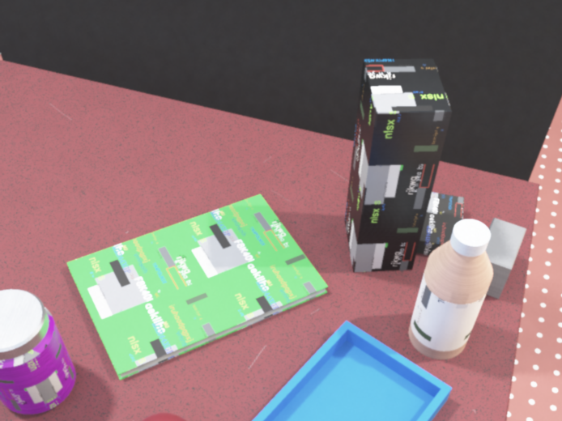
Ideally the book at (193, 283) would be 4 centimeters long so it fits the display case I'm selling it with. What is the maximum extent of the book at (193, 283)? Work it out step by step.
Distance ≈ 69.4 cm
Edge pixels: (93, 321), (291, 237)
Size in pixels = √((291 − 93)² + (321 − 237)²) = 215 px
Focal length ≈ 680 px
Physical size = distance × size in pixels / focal length = 69.4 × 215 / 680 = 21.9 cm
